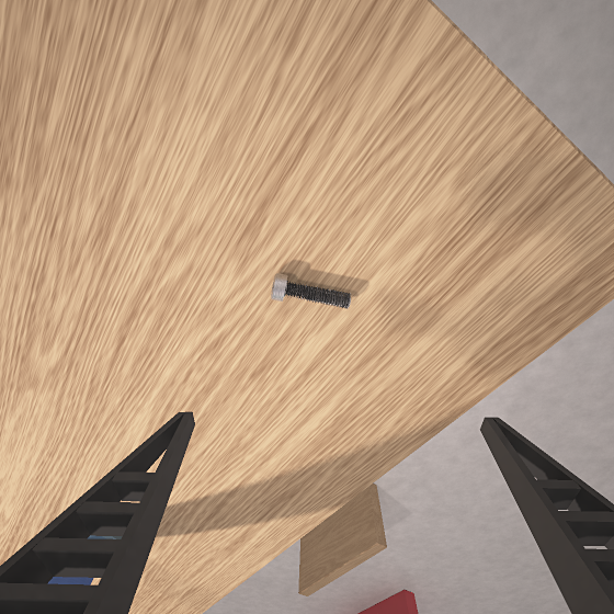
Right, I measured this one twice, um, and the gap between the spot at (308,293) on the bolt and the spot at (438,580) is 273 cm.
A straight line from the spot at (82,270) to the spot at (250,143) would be 15 cm long.
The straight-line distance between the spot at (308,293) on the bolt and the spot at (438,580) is 273 cm.
